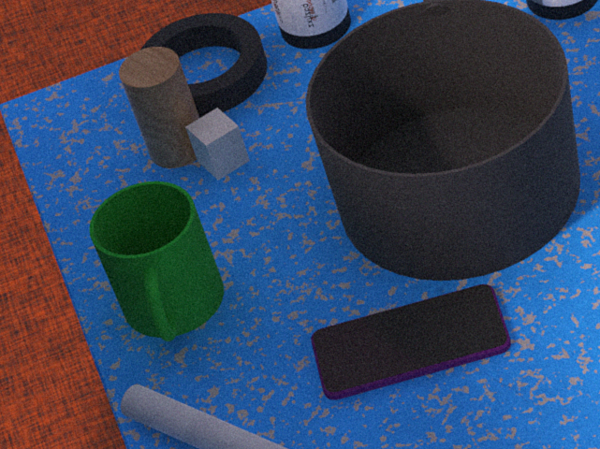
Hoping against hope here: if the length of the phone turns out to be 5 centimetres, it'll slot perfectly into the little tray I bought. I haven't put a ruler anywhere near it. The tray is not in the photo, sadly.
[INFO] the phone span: 14 centimetres
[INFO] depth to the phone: 143 centimetres
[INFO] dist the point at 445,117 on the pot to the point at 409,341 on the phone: 25 centimetres
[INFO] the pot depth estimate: 160 centimetres
